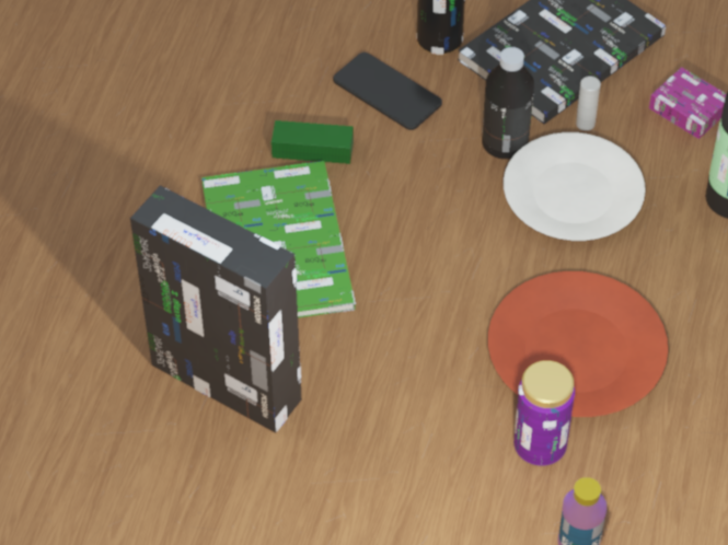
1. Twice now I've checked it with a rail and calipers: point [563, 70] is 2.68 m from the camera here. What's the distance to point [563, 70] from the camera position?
2.68 m
